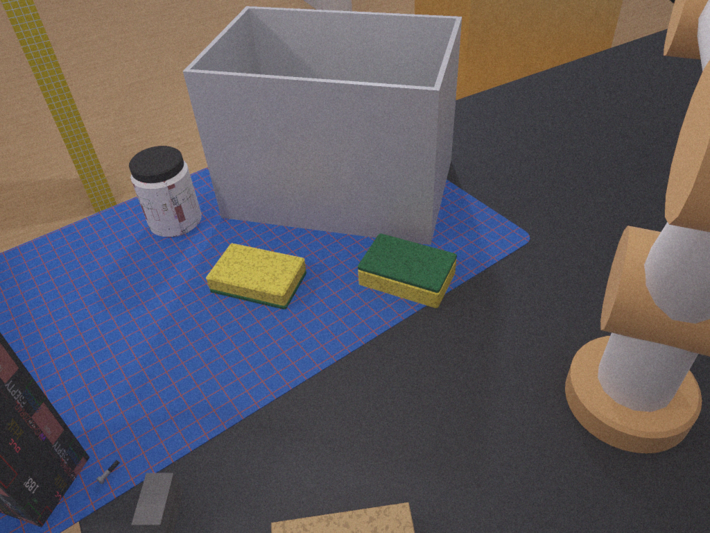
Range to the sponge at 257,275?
721 millimeters

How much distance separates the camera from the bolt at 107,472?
567 millimeters

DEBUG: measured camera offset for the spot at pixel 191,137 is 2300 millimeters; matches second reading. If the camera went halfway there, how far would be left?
1150 millimeters

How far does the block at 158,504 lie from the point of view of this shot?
506 millimeters

